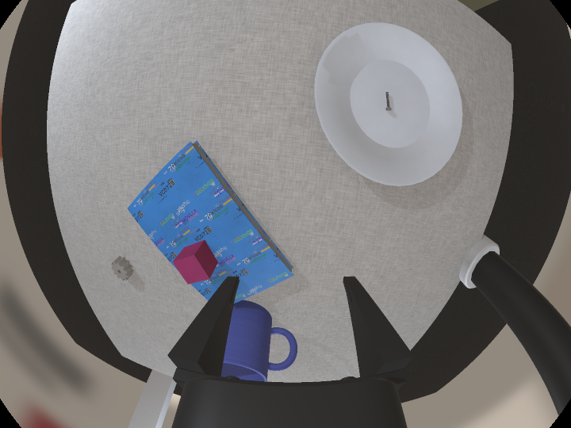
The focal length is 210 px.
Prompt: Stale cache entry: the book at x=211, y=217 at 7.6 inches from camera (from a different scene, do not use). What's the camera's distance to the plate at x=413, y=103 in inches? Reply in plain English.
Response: Relative to the camera, the plate at x=413, y=103 sits at a depth of 6.8 inches.

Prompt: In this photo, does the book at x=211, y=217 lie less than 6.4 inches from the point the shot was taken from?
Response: no

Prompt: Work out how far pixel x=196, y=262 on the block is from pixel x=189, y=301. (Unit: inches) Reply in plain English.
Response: Measured in 3D, the distance from pixel x=196, y=262 on the block to pixel x=189, y=301 is 5.3 inches.

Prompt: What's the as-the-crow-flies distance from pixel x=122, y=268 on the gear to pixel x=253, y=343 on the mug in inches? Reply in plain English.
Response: Pixel x=122, y=268 on the gear and pixel x=253, y=343 on the mug are 8.7 inches apart.

